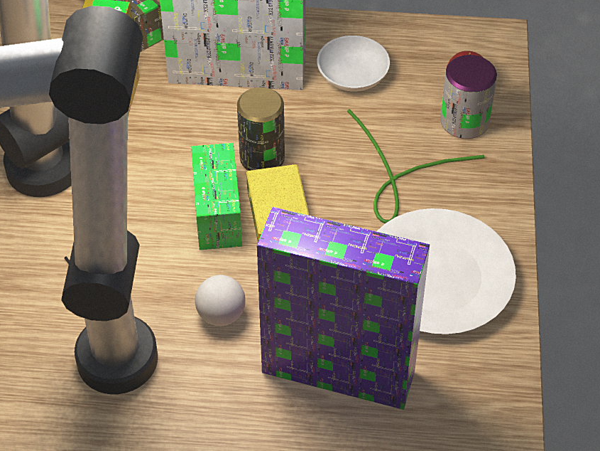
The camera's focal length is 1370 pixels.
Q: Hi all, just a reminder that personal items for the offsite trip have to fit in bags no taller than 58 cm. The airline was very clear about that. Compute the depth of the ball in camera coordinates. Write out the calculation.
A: Physical size: about 6.6 cm
Edge pixels: (194, 300), (245, 300)
Apparent size = 245 - 194 = 51 px
Depth = focal length * physical size / apparent size = 1370 * 6.6 / 51 = 177.3 cm
